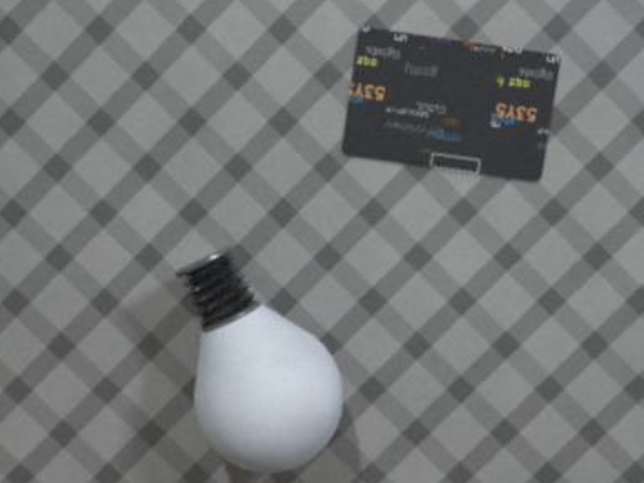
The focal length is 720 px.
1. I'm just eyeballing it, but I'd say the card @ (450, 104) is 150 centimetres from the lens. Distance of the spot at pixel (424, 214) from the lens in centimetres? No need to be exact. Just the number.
31
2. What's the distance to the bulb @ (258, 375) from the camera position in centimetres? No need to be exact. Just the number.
26
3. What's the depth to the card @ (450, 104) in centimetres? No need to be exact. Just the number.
31
